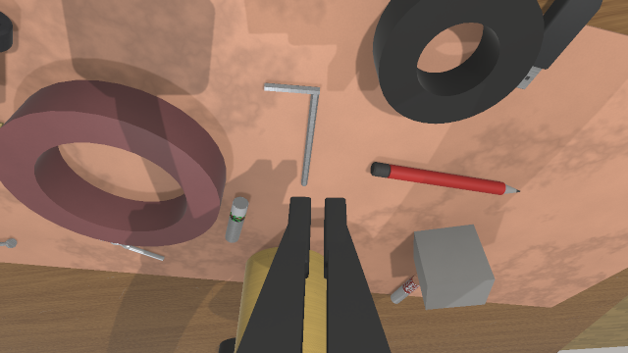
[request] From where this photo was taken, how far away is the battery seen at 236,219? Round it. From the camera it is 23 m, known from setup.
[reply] About 23cm, going by the photo. Is 23 m a typo?
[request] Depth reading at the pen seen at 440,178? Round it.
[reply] Roughly 21cm
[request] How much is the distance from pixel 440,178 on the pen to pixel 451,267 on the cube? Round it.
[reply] Roughly 7cm
